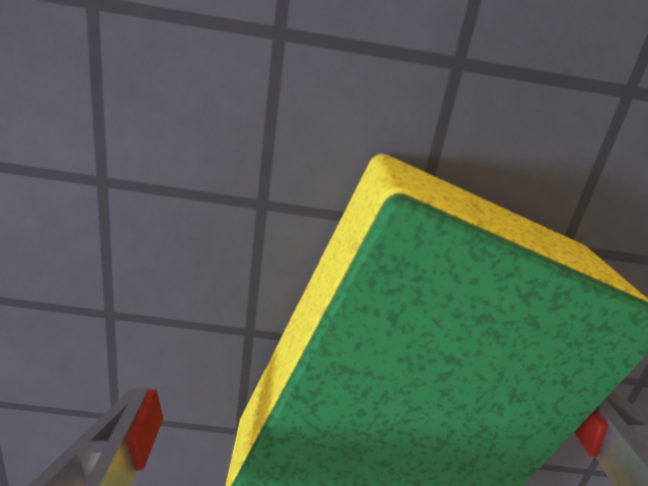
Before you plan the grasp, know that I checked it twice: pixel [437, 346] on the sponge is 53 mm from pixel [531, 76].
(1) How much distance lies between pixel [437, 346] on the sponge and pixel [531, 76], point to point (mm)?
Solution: 53 mm
